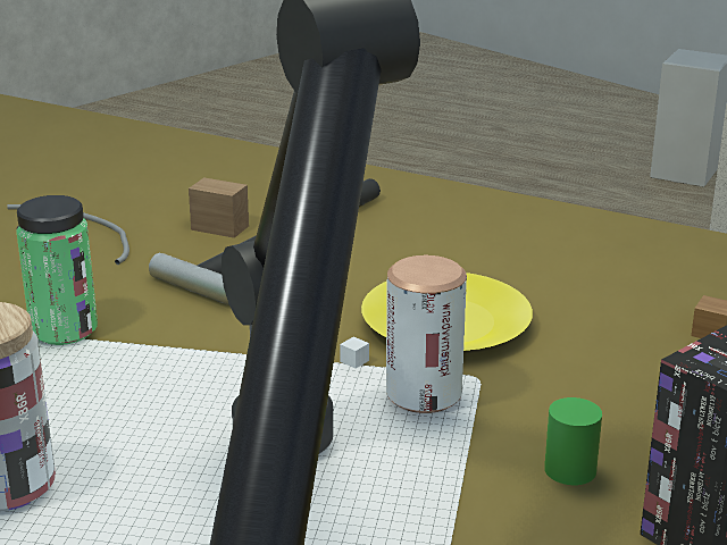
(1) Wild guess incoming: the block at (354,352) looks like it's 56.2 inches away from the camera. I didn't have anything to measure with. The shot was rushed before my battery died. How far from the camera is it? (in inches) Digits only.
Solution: 44.6
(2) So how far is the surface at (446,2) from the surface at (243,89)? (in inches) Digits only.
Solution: 41.8
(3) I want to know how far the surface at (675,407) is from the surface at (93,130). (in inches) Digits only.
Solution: 42.2
